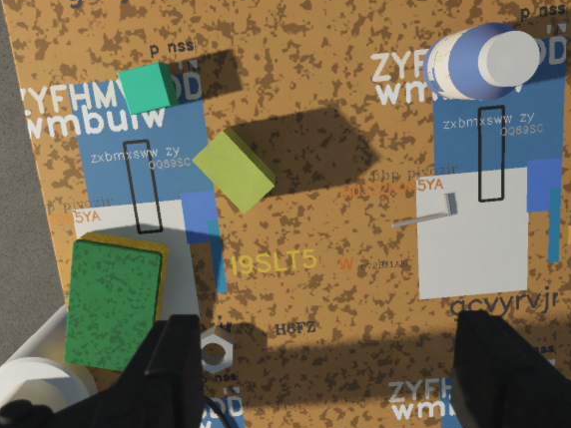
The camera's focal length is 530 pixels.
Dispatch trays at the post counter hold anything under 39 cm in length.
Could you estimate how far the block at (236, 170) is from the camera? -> 37.5 cm
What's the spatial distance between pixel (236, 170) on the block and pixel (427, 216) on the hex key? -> 16.3 cm
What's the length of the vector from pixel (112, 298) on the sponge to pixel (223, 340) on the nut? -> 9.5 cm
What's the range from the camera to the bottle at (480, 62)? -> 31 cm
